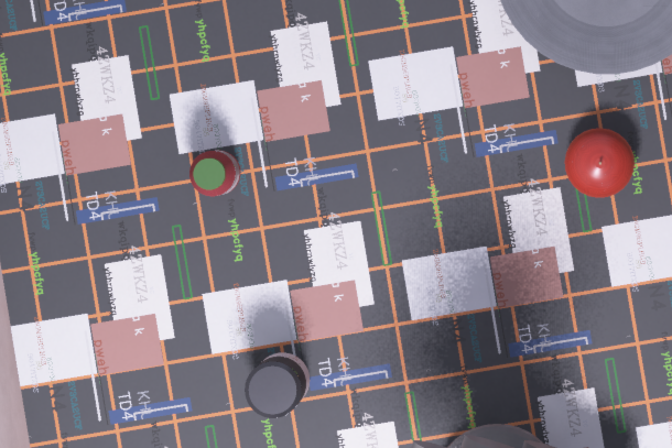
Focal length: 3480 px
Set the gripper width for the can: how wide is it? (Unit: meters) 0.05 metres
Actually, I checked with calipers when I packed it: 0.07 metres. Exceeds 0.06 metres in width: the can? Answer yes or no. yes
